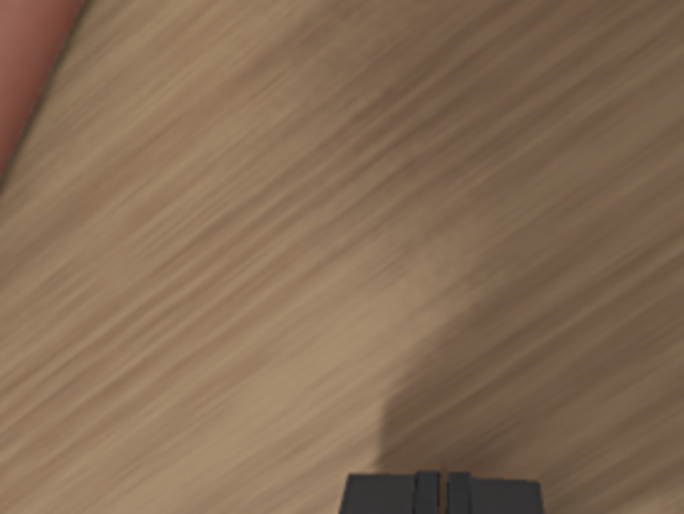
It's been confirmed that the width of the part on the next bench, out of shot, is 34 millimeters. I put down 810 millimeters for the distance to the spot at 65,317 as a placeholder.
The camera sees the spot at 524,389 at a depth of 107 millimeters.
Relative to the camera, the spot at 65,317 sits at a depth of 125 millimeters.
